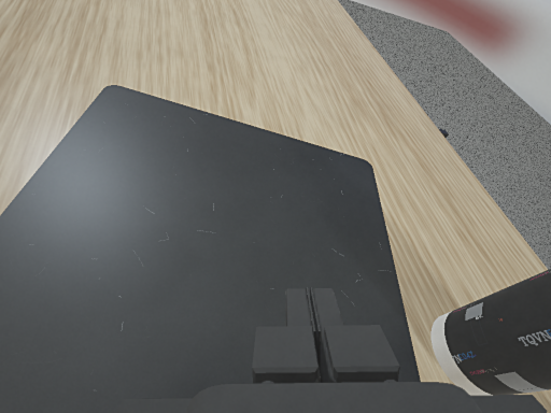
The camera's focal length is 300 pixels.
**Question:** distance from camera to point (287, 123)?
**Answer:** 36.1 centimetres.

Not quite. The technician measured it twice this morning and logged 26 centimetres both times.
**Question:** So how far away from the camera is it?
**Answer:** 26 centimetres.

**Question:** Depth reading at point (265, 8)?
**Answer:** 40.8 centimetres.

